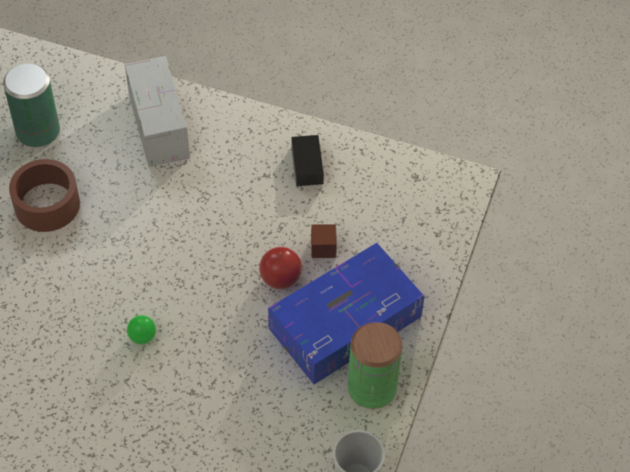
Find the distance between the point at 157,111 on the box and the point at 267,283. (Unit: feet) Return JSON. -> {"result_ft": 1}
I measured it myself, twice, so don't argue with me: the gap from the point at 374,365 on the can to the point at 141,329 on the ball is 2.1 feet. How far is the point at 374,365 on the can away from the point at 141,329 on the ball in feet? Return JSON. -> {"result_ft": 2.1}
